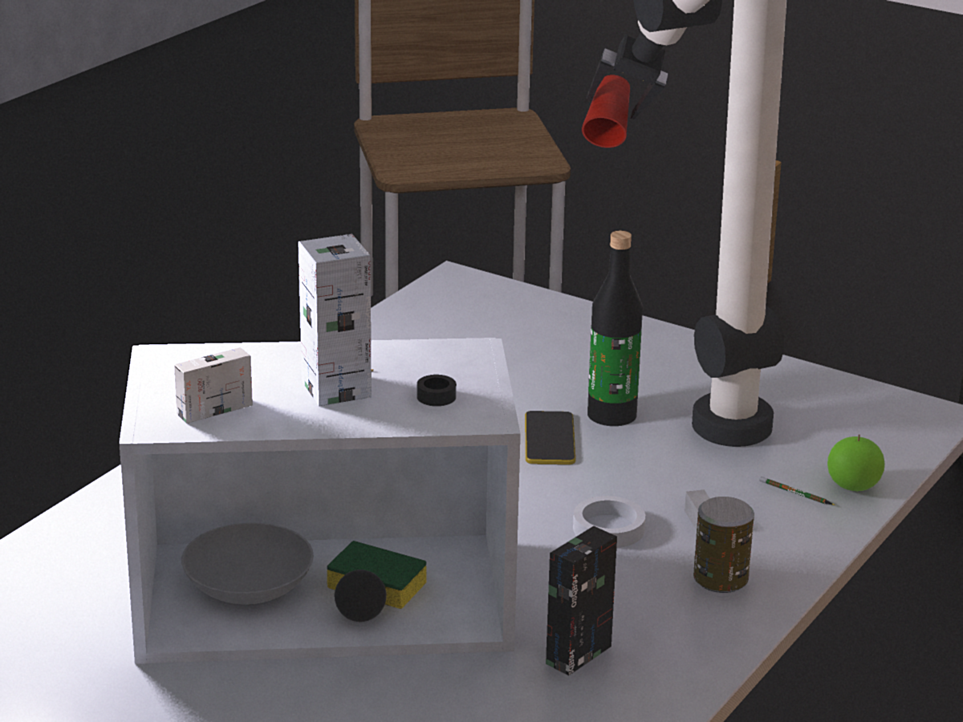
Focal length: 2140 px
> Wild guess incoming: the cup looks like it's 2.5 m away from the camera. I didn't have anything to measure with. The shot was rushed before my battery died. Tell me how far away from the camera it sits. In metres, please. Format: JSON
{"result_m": 3.38}
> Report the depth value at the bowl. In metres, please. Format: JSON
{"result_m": 2.86}
